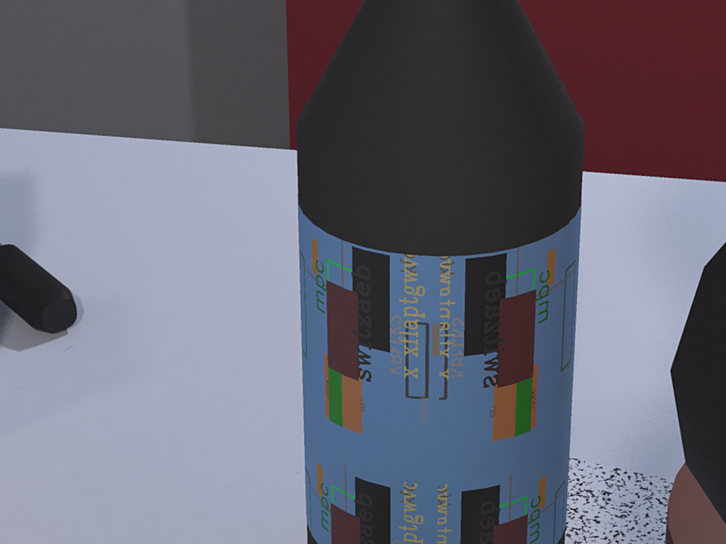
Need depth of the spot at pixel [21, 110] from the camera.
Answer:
2588 mm.
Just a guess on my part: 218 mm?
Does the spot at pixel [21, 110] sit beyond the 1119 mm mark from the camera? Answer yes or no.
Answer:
Yes.
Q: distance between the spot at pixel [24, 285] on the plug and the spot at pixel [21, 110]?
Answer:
2096 mm.
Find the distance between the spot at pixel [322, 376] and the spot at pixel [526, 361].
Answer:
44 mm.
